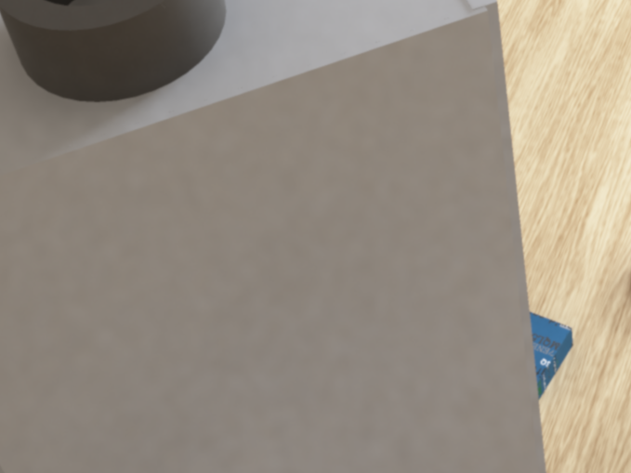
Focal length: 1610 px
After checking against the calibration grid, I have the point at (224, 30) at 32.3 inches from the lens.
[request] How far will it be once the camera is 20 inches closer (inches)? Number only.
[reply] 12.3
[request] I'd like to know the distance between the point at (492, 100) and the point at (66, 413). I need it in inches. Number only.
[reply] 11.8
